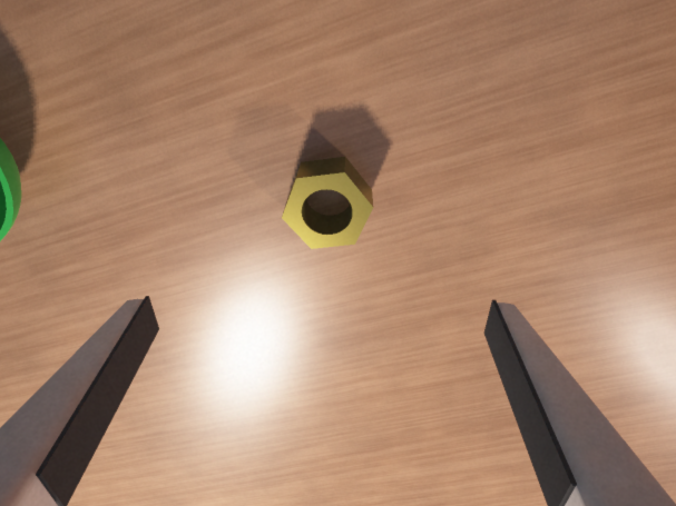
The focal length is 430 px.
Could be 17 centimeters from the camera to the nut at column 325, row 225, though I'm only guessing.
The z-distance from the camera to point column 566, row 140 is 20.3 centimeters.
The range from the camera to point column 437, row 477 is 36.3 centimeters.
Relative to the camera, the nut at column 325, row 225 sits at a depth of 22 centimeters.
